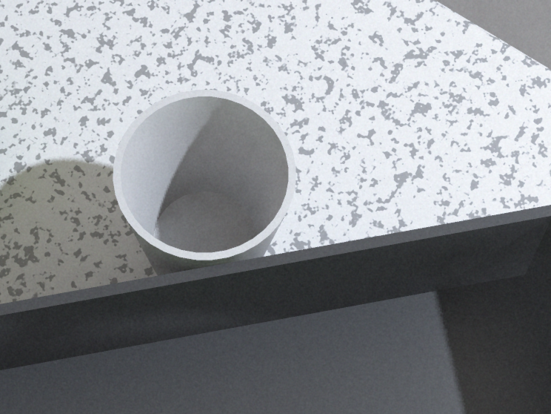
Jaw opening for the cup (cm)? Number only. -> 7.1
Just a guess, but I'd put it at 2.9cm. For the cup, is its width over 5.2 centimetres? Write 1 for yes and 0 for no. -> 1
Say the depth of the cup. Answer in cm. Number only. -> 83.2
